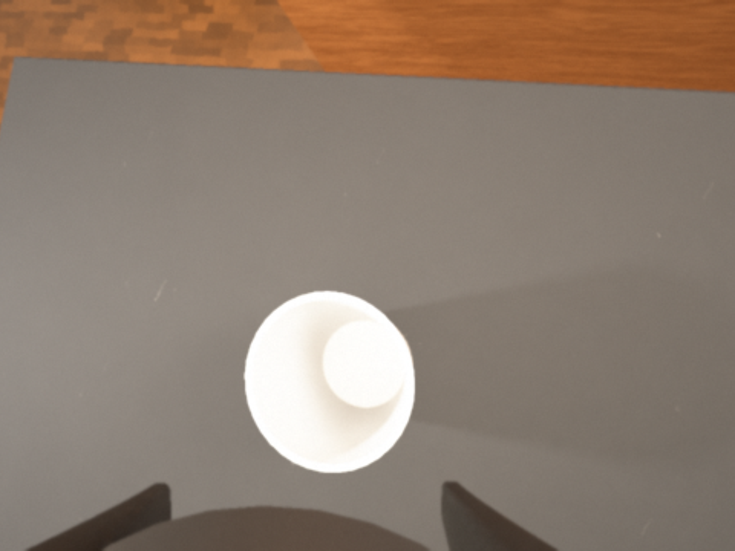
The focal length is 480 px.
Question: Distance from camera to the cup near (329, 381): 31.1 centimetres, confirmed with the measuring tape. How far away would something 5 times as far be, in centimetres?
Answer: 155.5 cm

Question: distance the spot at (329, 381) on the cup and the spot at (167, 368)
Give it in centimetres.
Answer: 12.7 cm

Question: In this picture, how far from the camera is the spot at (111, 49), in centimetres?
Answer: 142.9 cm

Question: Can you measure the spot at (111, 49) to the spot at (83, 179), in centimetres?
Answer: 134.4 cm

